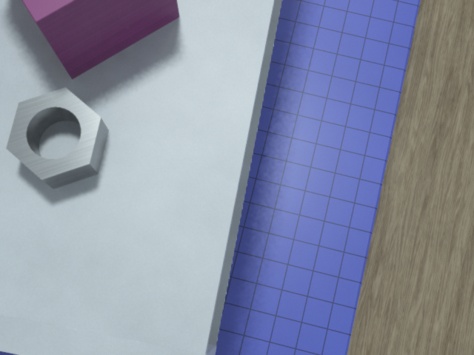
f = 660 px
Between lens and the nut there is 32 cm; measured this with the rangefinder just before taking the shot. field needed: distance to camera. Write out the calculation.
Depth: about 32.0 cm (from the question)
There's nothing to calculate: the depth is 32.0 cm.
